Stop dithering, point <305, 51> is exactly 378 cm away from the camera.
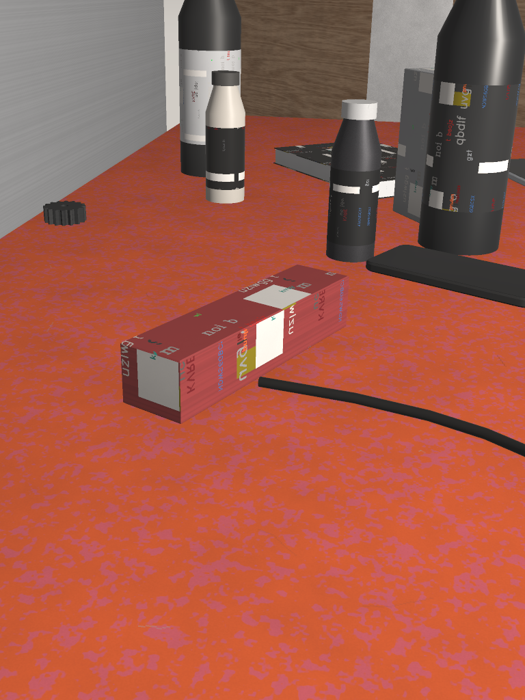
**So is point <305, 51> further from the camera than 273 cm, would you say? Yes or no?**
Yes.

